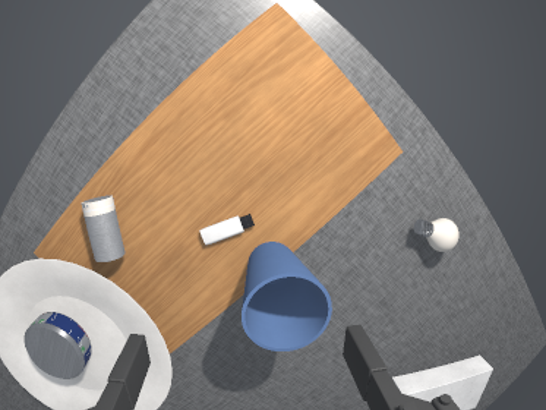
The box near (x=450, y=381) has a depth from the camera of 38cm.
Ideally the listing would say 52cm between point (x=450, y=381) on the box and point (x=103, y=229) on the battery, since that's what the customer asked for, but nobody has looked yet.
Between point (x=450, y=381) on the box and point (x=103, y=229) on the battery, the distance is 49cm.
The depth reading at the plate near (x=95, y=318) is 33cm.
